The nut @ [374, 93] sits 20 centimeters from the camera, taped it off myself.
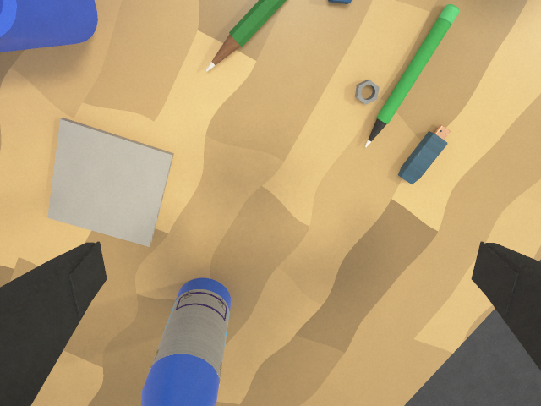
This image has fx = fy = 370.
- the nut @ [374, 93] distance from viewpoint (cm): 20
